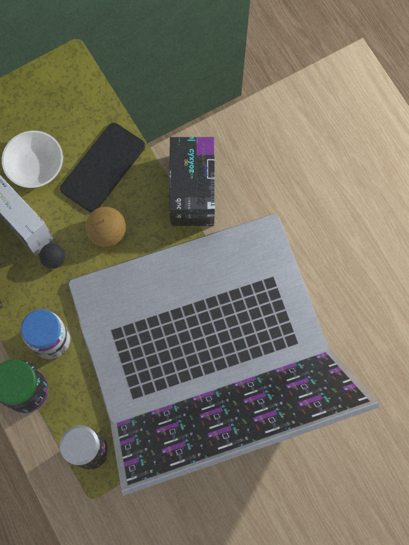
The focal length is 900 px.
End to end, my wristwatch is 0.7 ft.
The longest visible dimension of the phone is 0.5 ft.
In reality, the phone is 0.2 ft wide.
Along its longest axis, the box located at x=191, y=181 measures 0.5 ft.
